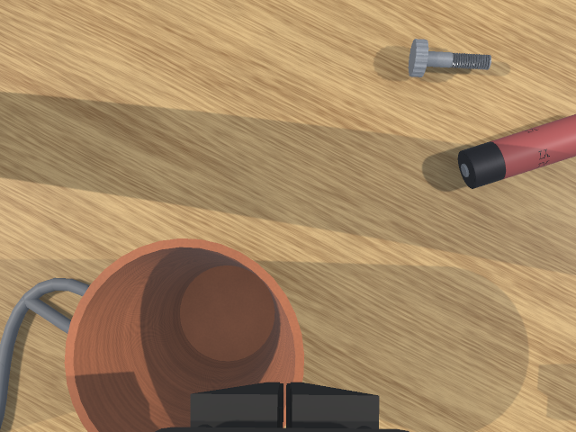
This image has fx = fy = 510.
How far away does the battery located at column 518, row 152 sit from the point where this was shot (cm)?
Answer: 25.3 cm
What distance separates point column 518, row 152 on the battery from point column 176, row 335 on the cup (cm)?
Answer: 19.7 cm
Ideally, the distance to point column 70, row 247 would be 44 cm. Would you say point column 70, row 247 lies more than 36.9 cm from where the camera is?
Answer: No
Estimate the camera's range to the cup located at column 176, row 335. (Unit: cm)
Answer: 26.2 cm
